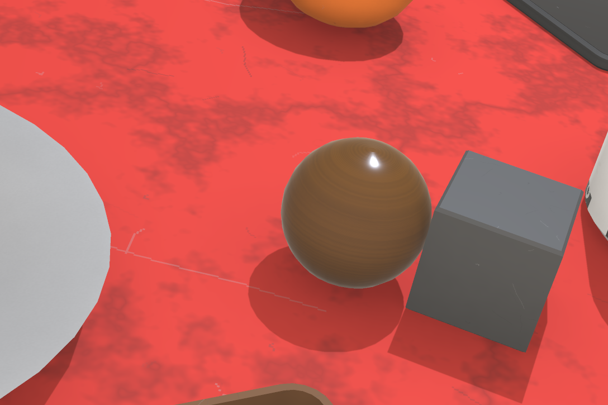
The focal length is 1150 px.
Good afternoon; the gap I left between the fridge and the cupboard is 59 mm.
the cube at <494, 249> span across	42 mm
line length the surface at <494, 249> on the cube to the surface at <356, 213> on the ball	46 mm
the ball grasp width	49 mm
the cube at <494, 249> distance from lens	364 mm
